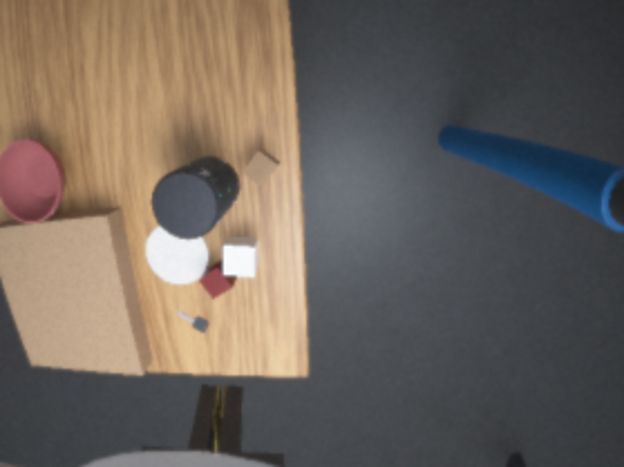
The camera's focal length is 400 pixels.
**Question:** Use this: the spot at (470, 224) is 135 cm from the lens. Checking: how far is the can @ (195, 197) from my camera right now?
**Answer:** Roughly 38.1 cm

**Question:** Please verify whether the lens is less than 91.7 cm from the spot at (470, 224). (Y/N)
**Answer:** N

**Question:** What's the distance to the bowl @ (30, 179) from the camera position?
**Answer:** Roughly 47.9 cm

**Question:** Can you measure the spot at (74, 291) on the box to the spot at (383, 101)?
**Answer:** Roughly 106.1 cm

